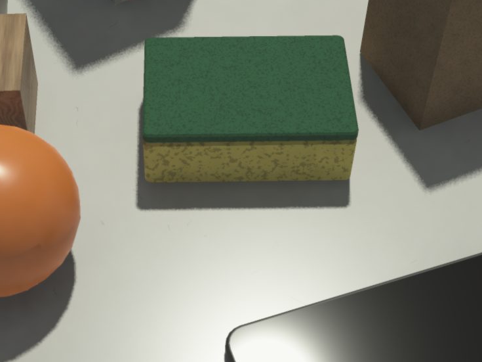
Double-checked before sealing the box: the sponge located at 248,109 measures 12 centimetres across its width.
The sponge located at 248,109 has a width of 12 centimetres.
